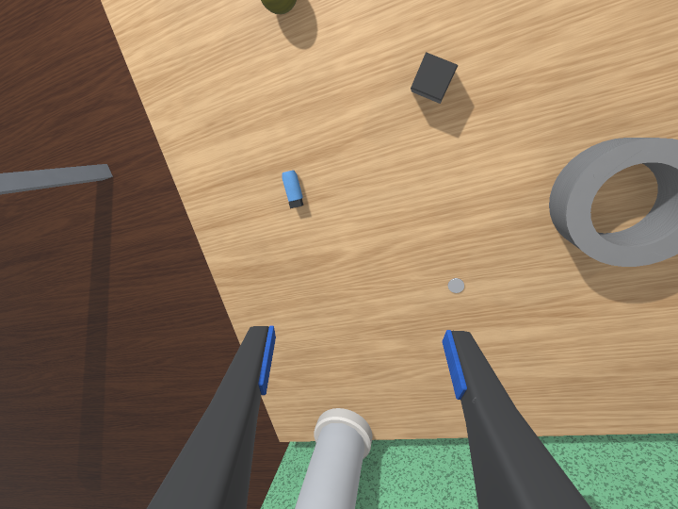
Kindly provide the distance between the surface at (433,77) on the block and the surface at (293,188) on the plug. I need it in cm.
19.1 centimeters
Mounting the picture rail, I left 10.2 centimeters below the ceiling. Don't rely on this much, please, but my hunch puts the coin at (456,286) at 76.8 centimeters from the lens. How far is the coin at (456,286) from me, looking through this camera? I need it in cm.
41.2 centimeters
